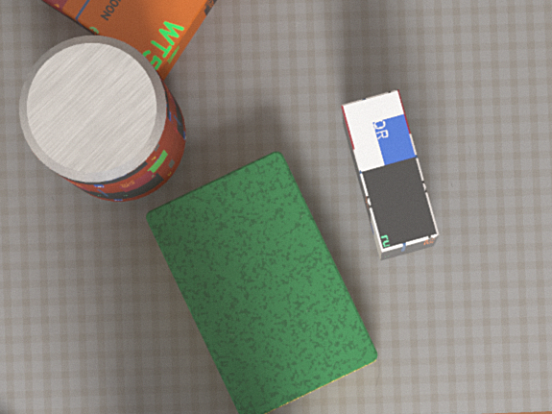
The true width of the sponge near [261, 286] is 7.2cm.
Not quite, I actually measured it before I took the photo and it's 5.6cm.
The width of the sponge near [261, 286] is 5.6cm.
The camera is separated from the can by 81.1cm.
